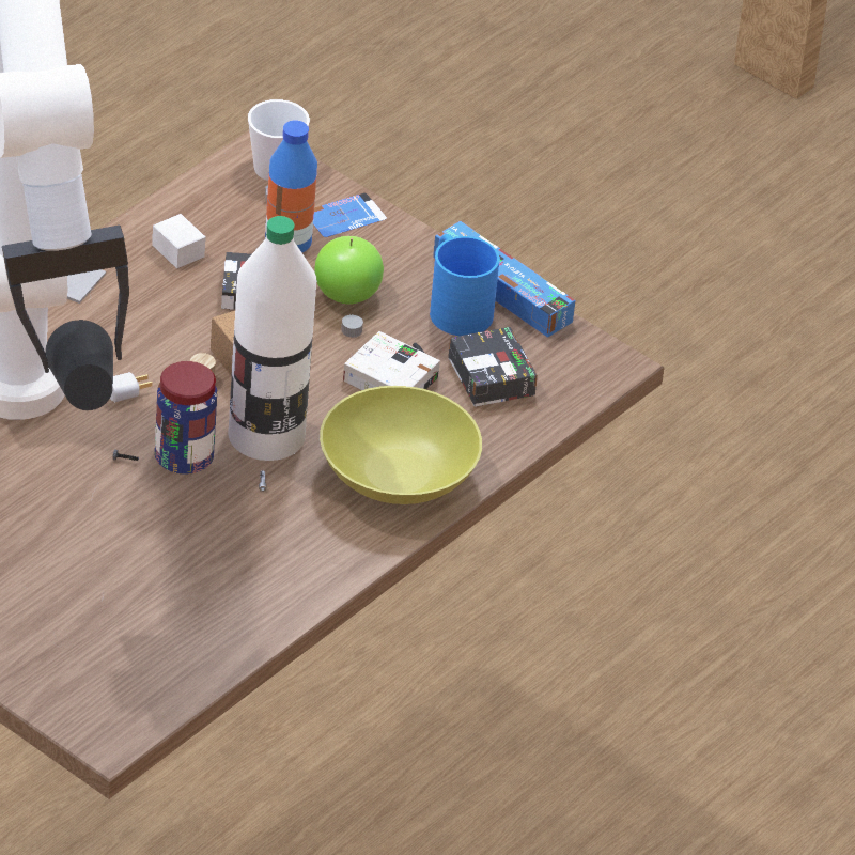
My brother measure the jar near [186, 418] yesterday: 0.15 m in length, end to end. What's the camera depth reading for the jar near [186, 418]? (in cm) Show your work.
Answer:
Real span ≈ 15.0 cm (as stated)
Opposite edges: (183, 474), (188, 361)
Span in the image = √((188 − 183)² + (474 − 361)²) = 113 px
Focal length ≈ 4920 px
Distance = focal length × real span ÷ span in the image = 4920 × 15.0 ÷ 113 = 653.1 cm
